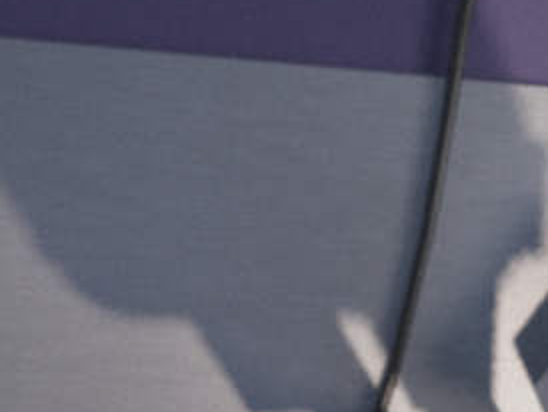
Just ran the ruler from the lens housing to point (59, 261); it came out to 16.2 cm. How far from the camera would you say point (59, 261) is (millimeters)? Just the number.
162

